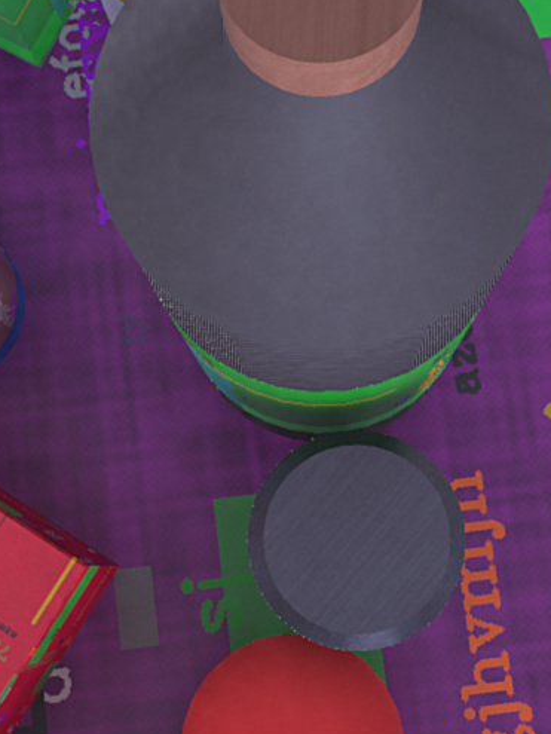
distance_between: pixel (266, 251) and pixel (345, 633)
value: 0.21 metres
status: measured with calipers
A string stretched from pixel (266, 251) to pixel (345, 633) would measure 0.21 metres.
